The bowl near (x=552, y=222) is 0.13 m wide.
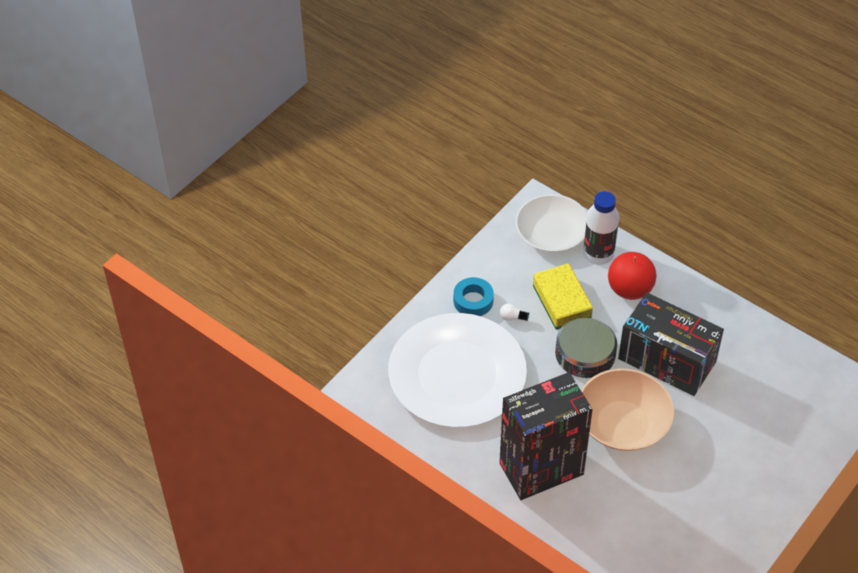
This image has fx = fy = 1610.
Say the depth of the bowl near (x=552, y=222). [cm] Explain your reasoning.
Actual size ≈ 13.0 cm (your figure)
Endpoints: (515, 223), (585, 223)
Size in the image = 585 - 515 = 70 px
Distance from the camera = focal length · actual size / size in the image = 1610 · 13.0 / 70 = 299.0 cm
